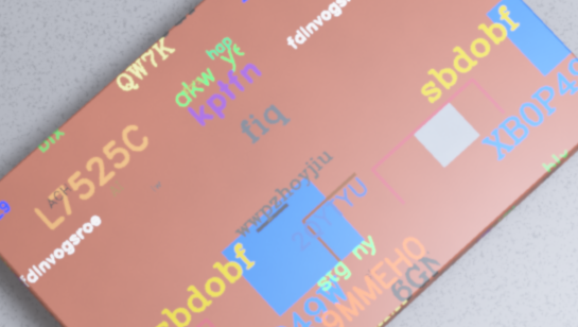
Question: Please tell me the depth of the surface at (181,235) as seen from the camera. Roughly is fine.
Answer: 1.2 m or so.

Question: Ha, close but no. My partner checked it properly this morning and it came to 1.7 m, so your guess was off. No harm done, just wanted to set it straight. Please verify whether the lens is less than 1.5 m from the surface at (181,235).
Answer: No.

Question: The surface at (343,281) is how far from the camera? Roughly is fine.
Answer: 1.7 m from the camera.

